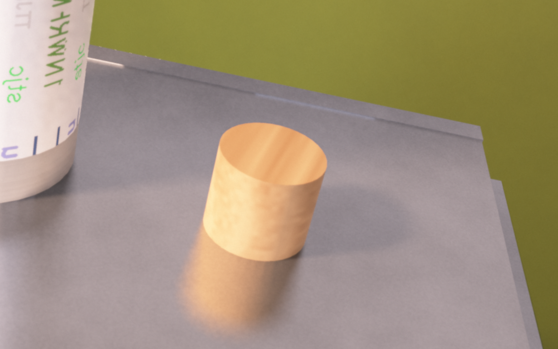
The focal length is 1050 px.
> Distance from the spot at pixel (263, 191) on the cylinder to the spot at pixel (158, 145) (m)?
0.066
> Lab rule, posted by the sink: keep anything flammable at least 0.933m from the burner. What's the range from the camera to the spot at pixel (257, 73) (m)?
0.964
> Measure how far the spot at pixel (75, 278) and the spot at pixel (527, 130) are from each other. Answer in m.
0.641
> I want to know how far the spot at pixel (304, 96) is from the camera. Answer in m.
0.397
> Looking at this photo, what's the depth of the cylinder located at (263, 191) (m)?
0.296
